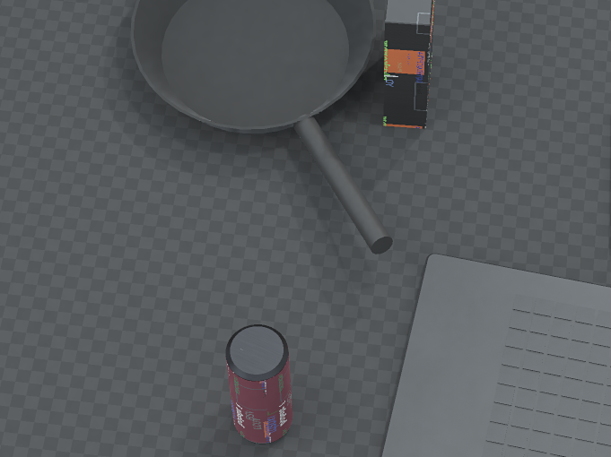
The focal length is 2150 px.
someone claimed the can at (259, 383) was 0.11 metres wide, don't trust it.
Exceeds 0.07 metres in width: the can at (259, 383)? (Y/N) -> N
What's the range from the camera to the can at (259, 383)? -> 1.8 metres
